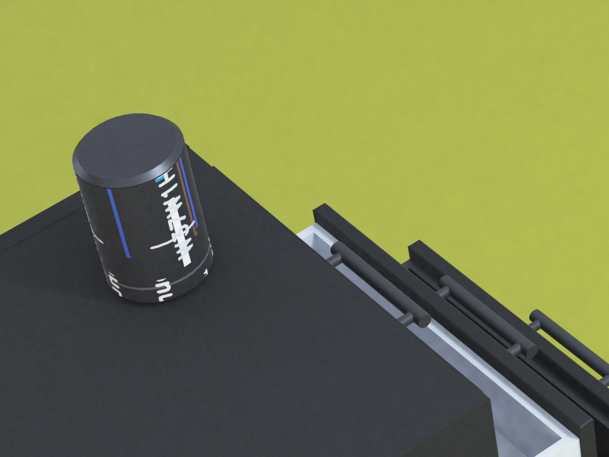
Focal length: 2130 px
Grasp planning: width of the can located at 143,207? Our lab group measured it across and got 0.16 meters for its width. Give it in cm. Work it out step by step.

Real span ≈ 16.0 cm (your figure)
So the width is 16.0 cm.
